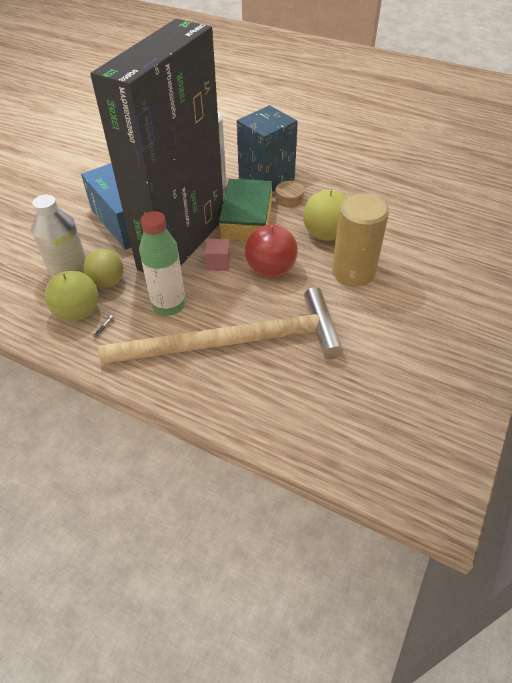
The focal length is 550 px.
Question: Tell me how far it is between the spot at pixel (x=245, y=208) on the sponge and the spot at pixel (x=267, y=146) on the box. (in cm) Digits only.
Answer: 11.1

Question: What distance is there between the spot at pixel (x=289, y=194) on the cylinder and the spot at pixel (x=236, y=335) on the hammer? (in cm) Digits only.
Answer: 32.4

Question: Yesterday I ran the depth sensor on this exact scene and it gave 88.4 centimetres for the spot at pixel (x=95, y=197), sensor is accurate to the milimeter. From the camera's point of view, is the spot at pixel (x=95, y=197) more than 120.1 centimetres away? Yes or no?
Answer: no

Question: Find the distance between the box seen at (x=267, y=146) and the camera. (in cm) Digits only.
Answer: 89.6

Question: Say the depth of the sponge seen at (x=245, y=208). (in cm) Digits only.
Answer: 88.1

